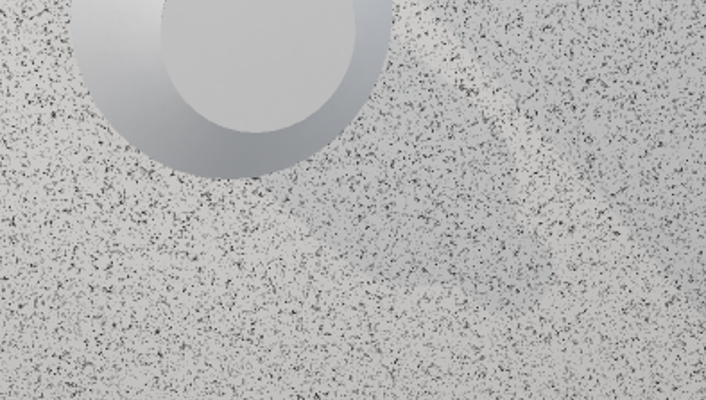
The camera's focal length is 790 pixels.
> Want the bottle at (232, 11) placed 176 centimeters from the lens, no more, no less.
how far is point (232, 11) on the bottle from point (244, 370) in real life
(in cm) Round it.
Around 21 centimeters
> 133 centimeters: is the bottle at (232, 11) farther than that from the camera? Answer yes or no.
No
